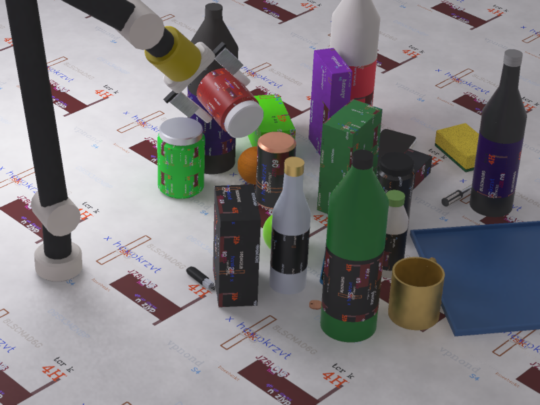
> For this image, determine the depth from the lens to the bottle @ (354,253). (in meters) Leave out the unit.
2.08
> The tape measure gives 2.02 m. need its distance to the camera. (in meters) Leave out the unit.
2.02
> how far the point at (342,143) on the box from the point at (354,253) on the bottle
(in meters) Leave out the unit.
0.33
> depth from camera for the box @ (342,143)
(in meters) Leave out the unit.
2.3
